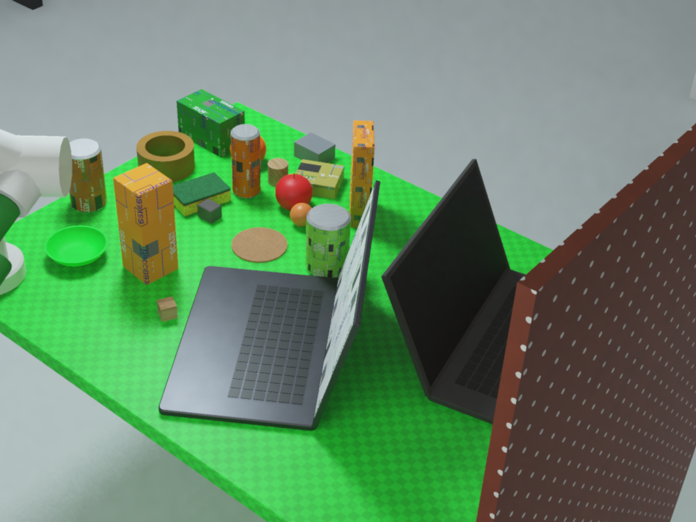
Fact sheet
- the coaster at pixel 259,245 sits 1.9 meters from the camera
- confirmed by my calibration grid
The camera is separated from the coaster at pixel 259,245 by 1.9 meters.
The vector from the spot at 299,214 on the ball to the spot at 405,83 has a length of 1.94 meters.
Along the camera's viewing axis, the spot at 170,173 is 2.03 meters out.
